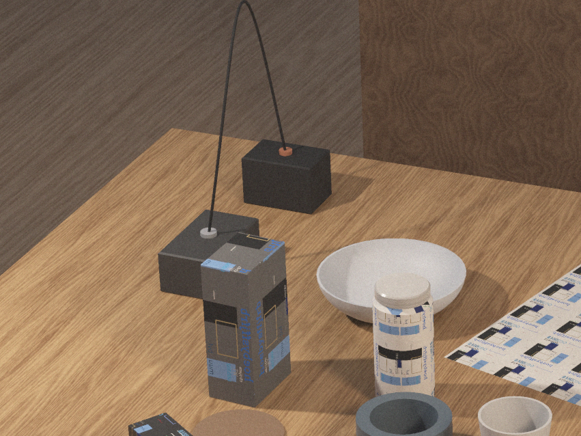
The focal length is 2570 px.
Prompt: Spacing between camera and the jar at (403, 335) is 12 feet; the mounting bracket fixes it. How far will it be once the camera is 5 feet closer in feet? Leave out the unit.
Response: 7

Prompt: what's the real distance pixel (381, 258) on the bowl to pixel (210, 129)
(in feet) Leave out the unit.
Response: 8.2

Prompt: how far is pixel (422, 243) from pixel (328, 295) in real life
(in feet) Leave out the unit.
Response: 0.7

